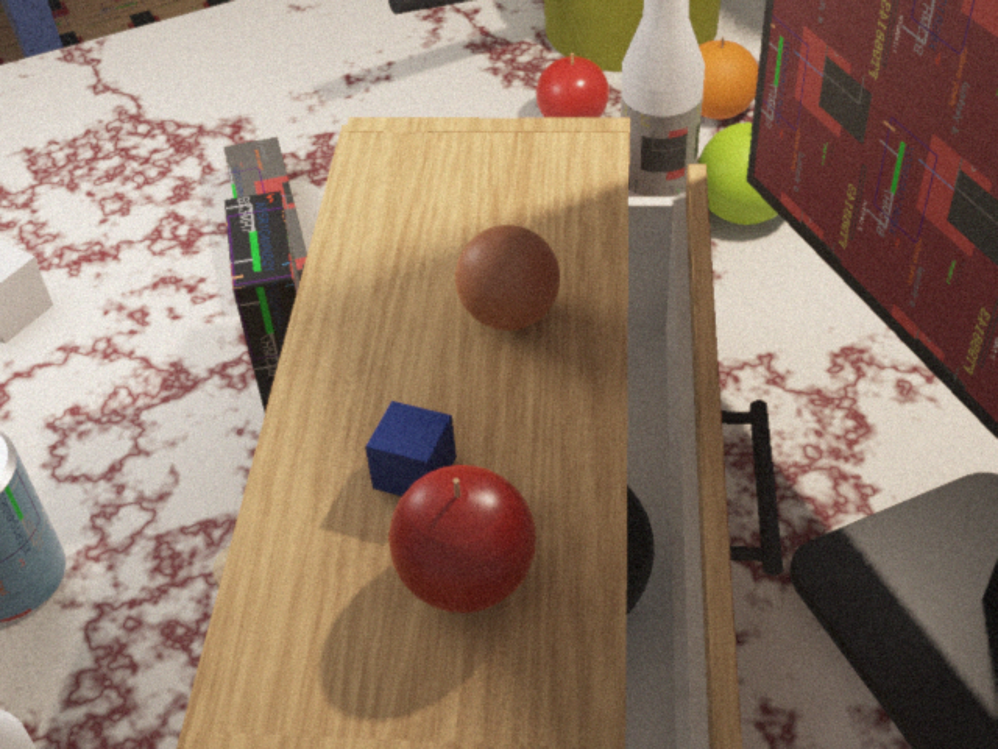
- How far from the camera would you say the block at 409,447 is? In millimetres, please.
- About 620mm.
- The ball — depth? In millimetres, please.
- Close to 678mm.
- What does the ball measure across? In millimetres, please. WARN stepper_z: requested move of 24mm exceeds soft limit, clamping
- I'd estimate 54mm.
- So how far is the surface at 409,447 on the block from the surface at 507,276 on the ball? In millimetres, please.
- The distance is about 113mm.
